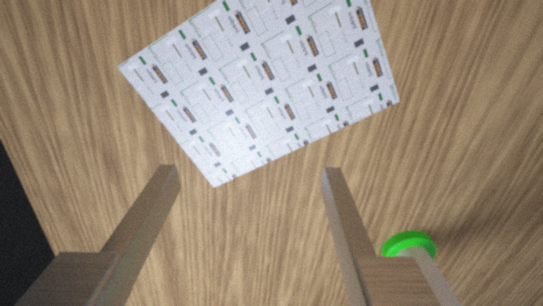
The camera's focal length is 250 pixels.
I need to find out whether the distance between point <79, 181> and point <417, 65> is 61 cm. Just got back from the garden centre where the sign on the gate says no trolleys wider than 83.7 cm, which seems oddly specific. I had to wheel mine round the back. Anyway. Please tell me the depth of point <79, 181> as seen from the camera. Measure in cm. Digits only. 39.9
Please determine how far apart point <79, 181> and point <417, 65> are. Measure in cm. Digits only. 51.2
